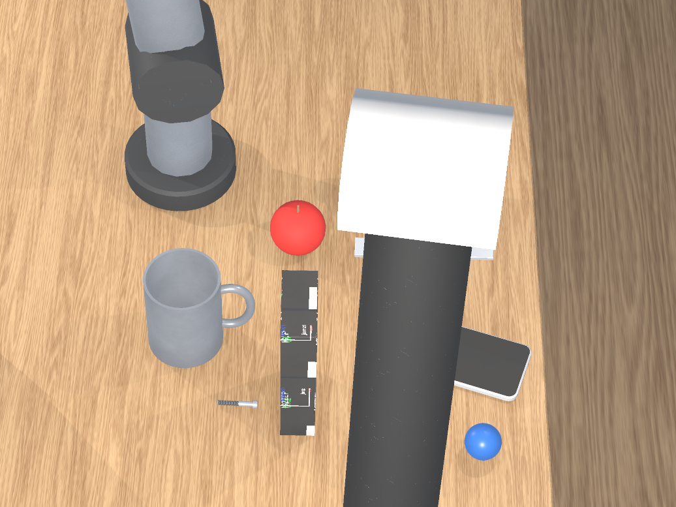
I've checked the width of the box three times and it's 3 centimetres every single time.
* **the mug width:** 10 centimetres
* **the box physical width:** 3 centimetres
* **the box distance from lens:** 152 centimetres
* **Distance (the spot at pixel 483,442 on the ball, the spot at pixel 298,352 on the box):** 19 centimetres
